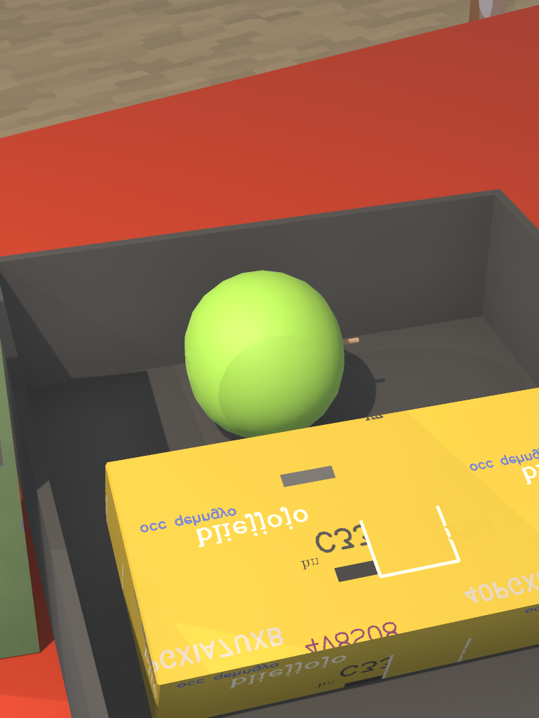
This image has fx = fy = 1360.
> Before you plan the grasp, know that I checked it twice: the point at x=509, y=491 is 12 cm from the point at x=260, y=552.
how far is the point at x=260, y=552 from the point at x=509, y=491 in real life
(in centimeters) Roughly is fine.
12 cm.
